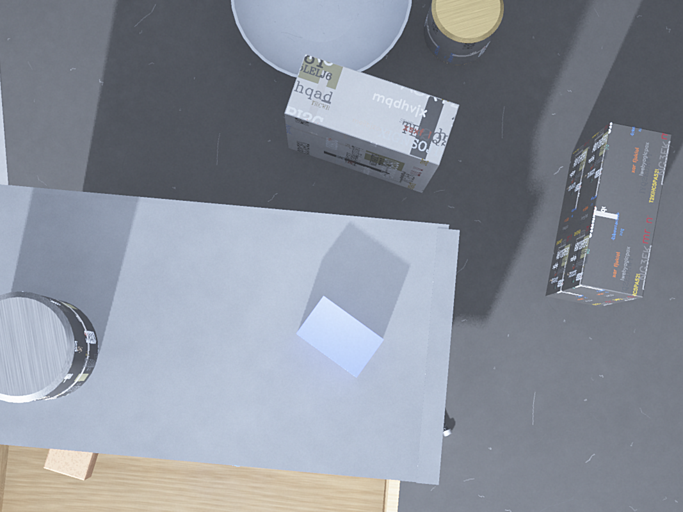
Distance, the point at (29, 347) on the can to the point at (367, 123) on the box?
48.7 centimetres
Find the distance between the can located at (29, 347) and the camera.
90.8 centimetres
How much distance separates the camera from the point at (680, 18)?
151.8 centimetres
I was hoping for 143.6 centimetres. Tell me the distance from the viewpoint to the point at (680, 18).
151.8 centimetres
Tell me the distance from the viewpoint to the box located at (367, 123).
129.4 centimetres
